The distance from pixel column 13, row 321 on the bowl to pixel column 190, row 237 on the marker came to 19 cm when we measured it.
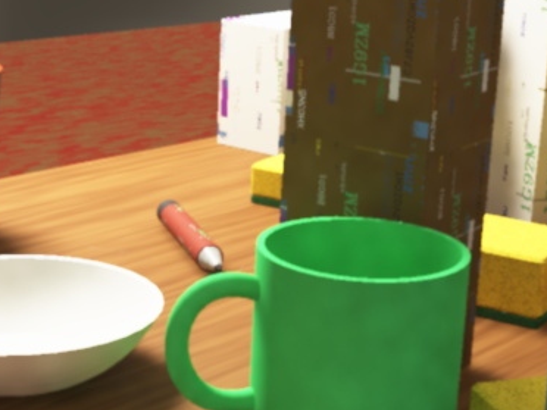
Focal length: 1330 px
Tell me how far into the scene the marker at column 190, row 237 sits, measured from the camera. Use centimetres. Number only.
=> 96.4
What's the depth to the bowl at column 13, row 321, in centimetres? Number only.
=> 80.7
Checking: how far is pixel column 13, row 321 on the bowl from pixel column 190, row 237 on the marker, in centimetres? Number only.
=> 19
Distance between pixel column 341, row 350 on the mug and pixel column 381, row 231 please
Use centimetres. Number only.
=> 10.7
